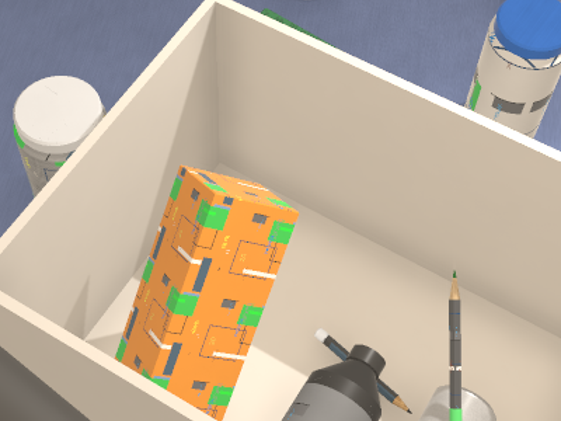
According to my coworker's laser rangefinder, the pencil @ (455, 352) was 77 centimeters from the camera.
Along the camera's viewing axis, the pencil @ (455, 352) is 77 centimeters out.
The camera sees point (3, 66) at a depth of 101.9 centimeters.
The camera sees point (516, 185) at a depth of 75.4 centimeters.
